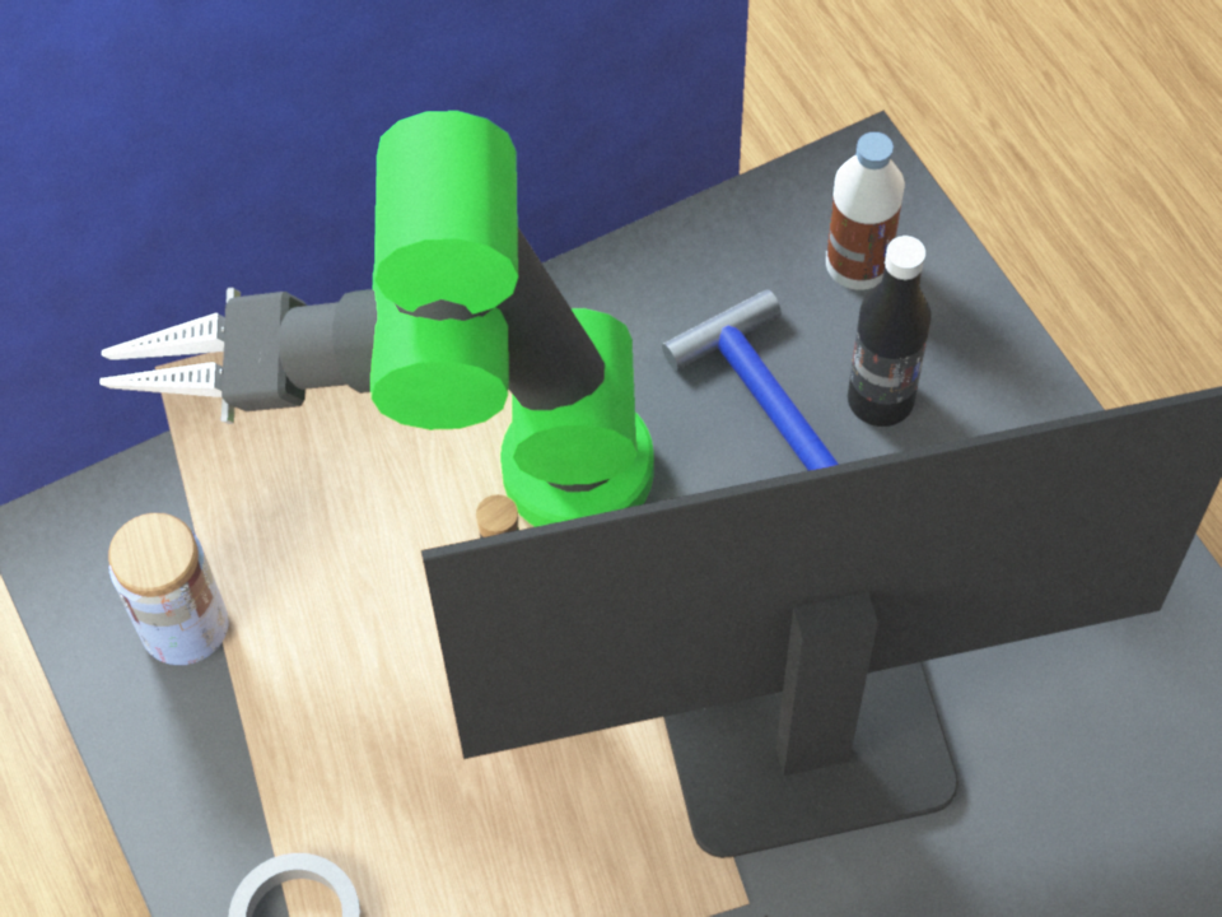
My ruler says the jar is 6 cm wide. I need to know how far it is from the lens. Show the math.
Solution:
Physical span ≈ 6.0 cm (given)
Opposite edges: (125, 606), (210, 572)
Apparent span = √((210 − 125)² + (606 − 572)²) = 92 px
Focal length ≈ 2260 px
Distance = focal length × physical span ÷ apparent span = 2260 × 6.0 ÷ 92 = 147.4 cm
